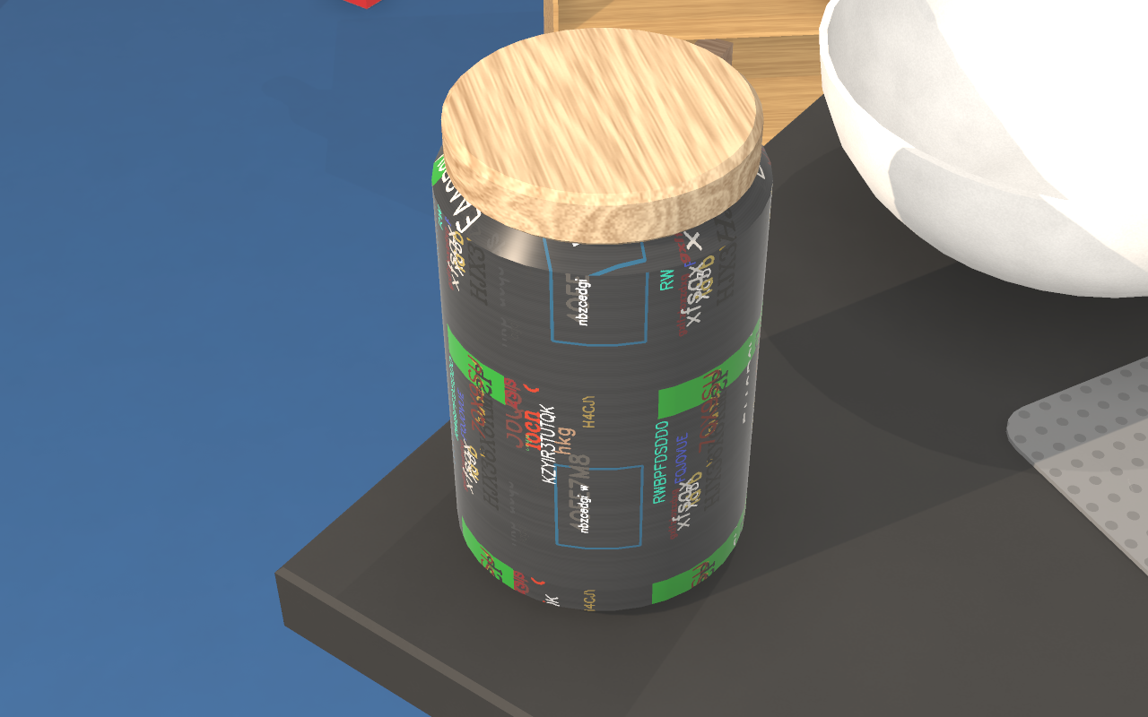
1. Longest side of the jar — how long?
16.3 centimetres, roughly.
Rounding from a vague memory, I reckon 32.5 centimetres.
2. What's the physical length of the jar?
Around 16.3 centimetres long.
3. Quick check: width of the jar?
Close to 8.5 centimetres.
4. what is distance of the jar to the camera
I'd estimate 40.8 centimetres.
